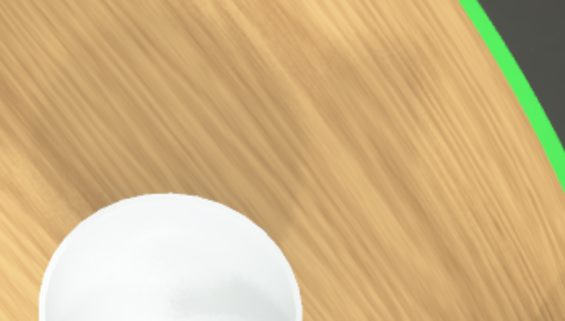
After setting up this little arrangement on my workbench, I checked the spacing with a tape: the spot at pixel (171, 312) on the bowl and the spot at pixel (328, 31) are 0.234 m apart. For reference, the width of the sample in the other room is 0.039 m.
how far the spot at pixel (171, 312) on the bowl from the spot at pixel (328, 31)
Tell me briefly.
0.234 m
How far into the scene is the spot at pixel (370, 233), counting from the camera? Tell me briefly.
0.401 m.
